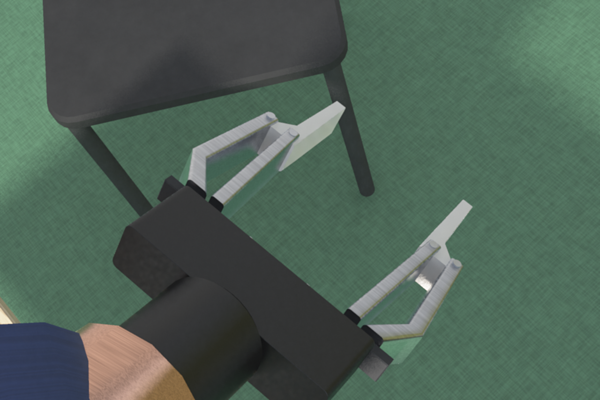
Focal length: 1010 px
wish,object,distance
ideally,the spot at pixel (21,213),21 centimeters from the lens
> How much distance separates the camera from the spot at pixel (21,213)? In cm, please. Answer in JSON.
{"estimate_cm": 192.4}
